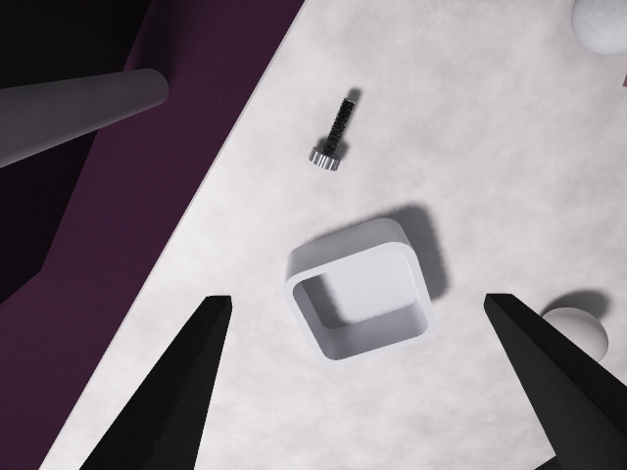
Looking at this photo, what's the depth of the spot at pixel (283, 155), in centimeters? 29.5 centimeters
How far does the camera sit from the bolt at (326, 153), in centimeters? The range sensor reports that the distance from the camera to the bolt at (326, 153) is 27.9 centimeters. 27.9 centimeters
